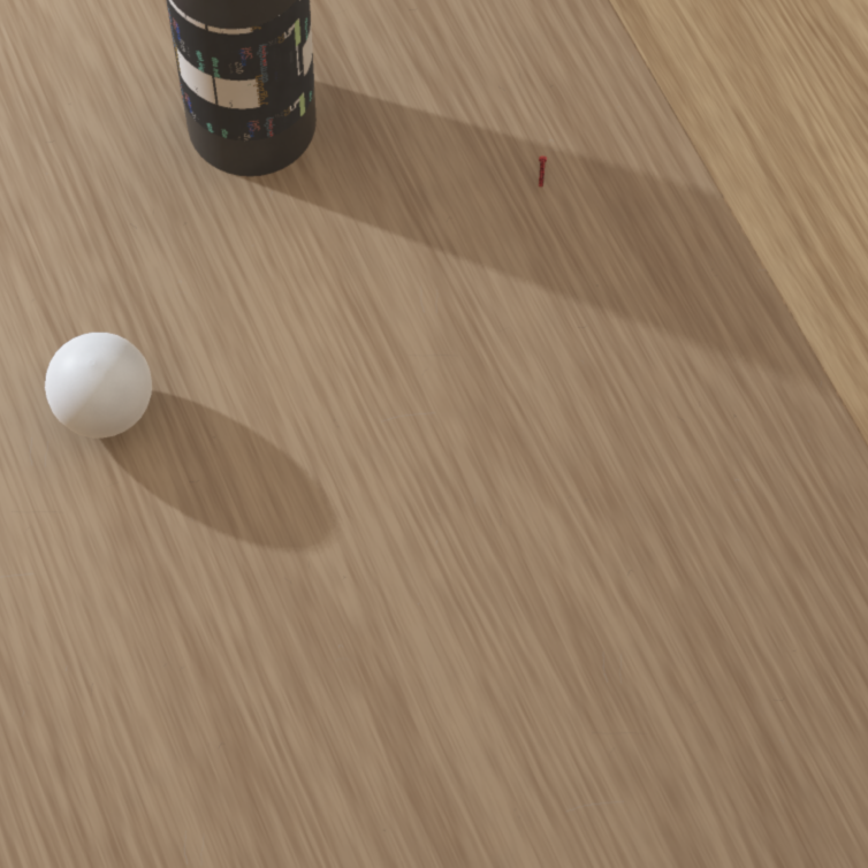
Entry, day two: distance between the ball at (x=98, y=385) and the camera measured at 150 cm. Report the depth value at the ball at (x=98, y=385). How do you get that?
Depth = 150.0 cm (given)
No estimate is needed, so the answer is 150.0 cm.
